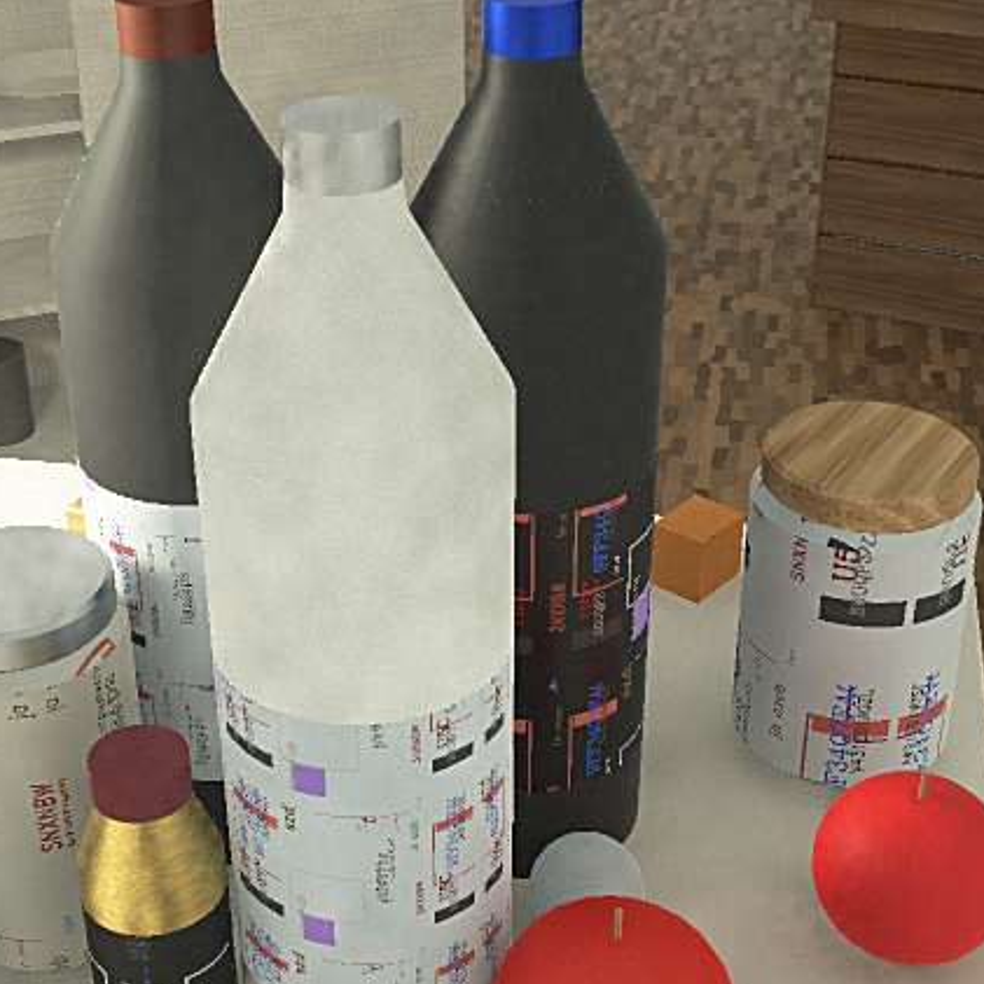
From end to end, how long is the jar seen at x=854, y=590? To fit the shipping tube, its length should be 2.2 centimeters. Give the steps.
Distance from the camera: about 68.3 cm
Edges: (825, 783), (879, 403)
Apparent size = sqrt((879 - 825)^2 + (783 - 403)^2) = 384 px
Focal length: about 1800 px
Physical size = distance from the camera * apparent size / focal length = 68.3 * 384 / 1800 = 14.6 cm
